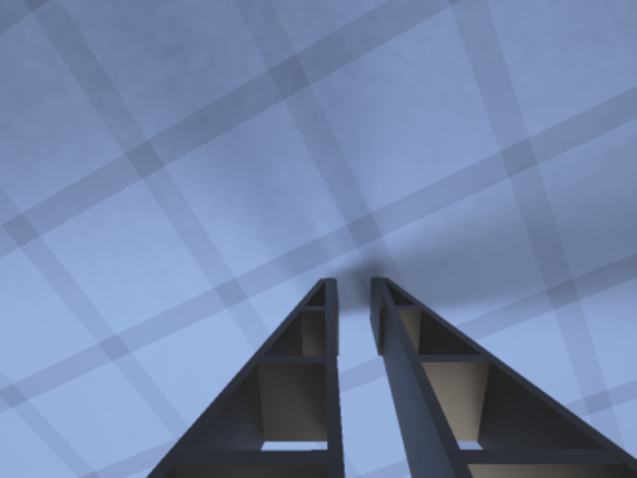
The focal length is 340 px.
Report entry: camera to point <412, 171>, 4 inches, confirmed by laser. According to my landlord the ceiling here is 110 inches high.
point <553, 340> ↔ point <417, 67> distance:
4 inches
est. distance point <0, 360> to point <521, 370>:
7 inches
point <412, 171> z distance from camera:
4 inches
